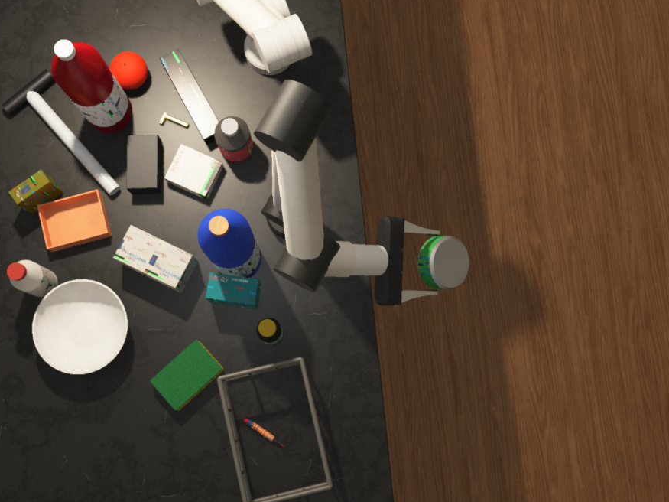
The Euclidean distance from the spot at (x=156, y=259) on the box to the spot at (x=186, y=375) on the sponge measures 0.7 feet.
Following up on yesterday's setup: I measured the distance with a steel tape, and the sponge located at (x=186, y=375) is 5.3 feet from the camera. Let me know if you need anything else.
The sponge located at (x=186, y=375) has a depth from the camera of 5.3 feet.
